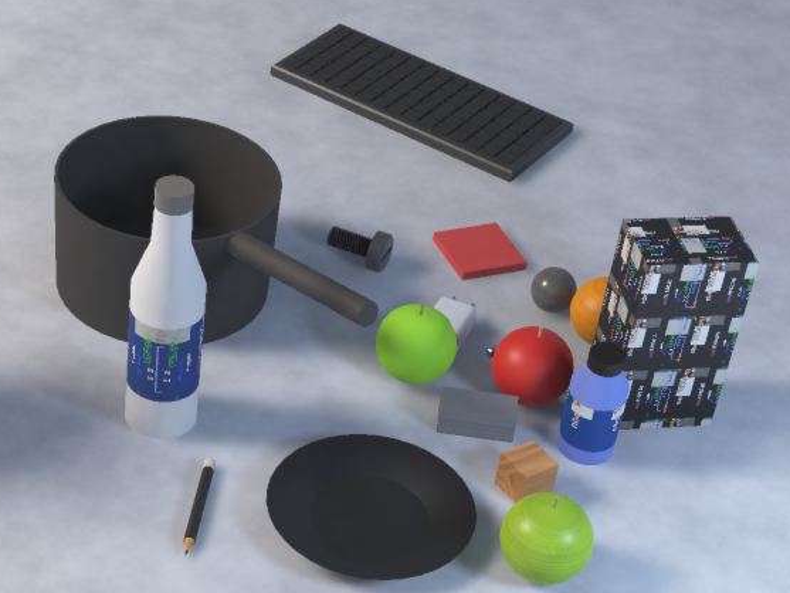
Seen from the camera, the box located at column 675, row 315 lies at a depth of 1.58 m.
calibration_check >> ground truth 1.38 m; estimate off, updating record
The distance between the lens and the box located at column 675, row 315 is 1.38 m.
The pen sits 1.33 m from the camera.
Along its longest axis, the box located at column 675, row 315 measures 0.17 m.
